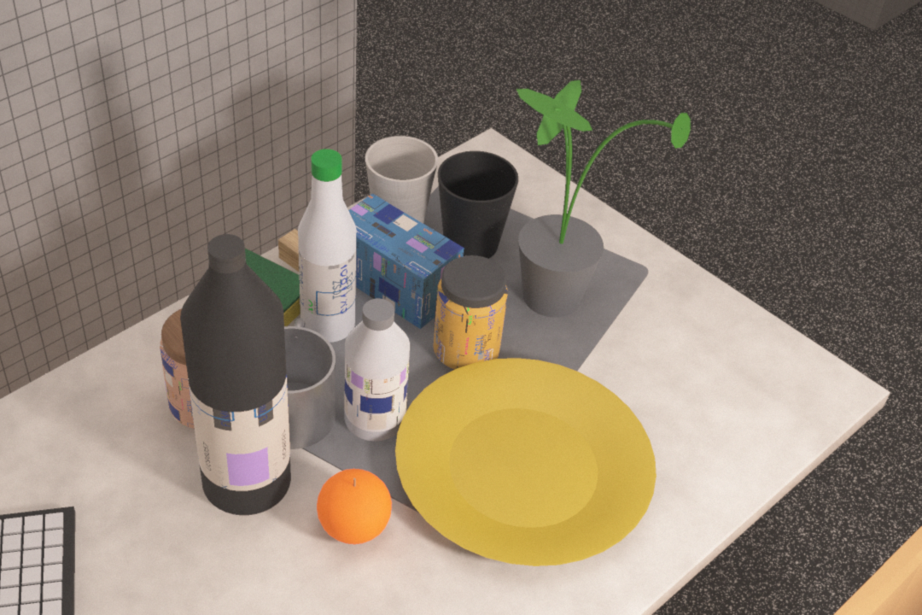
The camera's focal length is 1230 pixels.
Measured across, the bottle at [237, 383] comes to 8 cm.
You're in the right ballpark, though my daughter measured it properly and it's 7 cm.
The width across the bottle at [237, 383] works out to 7 cm.
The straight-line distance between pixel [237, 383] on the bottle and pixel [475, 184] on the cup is 42 cm.
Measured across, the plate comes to 21 cm.
